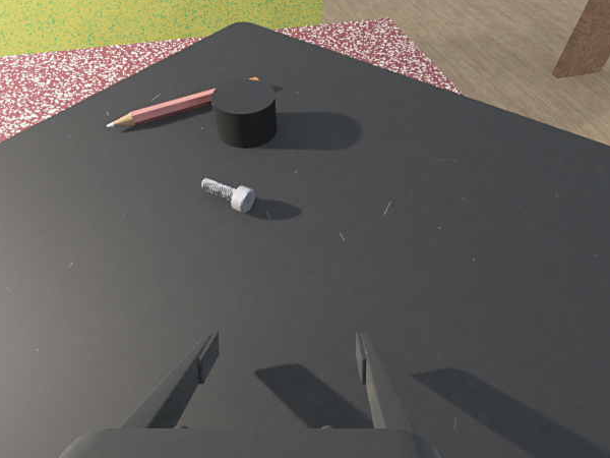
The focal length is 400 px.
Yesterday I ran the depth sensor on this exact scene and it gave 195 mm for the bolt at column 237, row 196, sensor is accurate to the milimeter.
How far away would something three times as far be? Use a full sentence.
That comes to 585 mm.
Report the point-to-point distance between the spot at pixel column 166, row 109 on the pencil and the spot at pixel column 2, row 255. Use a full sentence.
Between the spot at pixel column 166, row 109 on the pencil and the spot at pixel column 2, row 255, the distance is 118 mm.
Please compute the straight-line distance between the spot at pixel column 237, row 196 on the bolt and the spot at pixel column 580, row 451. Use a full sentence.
Measured in 3D, the distance from the spot at pixel column 237, row 196 on the bolt to the spot at pixel column 580, row 451 is 168 mm.
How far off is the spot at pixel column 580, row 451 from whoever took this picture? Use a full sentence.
The range from the camera to the spot at pixel column 580, row 451 is 134 mm.
